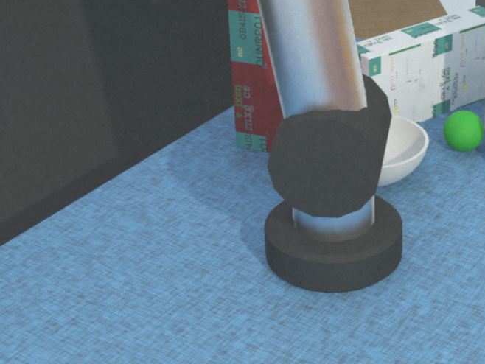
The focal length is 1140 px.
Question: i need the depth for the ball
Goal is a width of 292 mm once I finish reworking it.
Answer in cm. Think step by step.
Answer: Real size ≈ 3.9 cm
Opposite edges: (443, 131), (483, 131)
Size in the image = 483 - 443 = 40 px
Distance from the camera = focal length · real size / size in the image = 1140 · 3.9 / 40 = 111.2 cm
